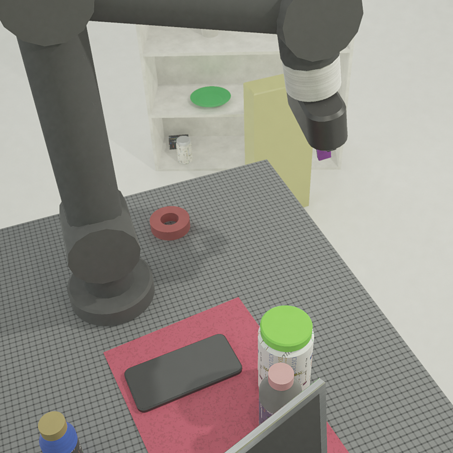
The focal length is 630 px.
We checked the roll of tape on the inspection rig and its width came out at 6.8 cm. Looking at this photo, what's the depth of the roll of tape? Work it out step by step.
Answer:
Real span ≈ 6.8 cm (your figure)
Edges: (150, 226), (189, 220)
Apparent span = √((189 - 150)² + (226 - 220)²) = 39 px
Depth = focal length × real span / apparent span = 630 × 6.8 / 39 = 109.8 cm
